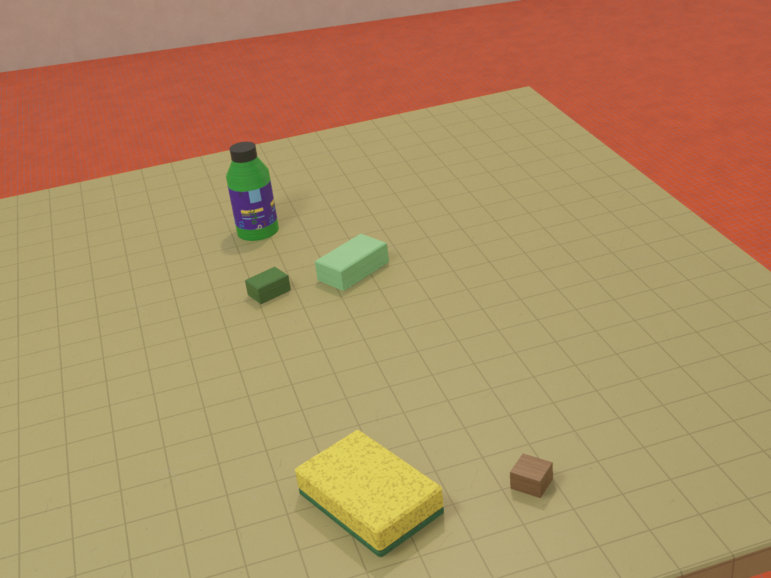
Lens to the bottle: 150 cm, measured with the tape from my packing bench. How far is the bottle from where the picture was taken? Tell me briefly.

No need to estimate: it's 150 cm.

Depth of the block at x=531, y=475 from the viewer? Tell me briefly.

It's 102 cm away.

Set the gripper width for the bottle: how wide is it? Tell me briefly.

6.1 cm

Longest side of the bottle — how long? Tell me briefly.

14.7 cm end to end.

